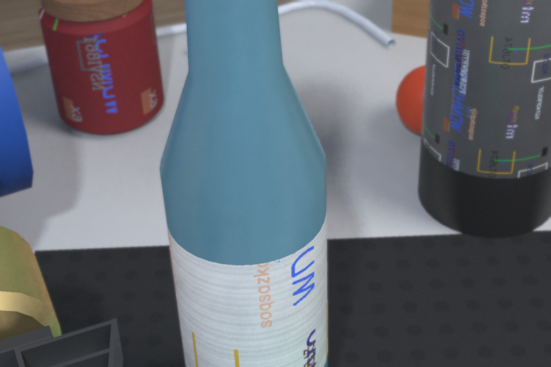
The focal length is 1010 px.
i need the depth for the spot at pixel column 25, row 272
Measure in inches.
13.5 in.

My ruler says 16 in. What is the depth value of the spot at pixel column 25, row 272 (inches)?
16 in.

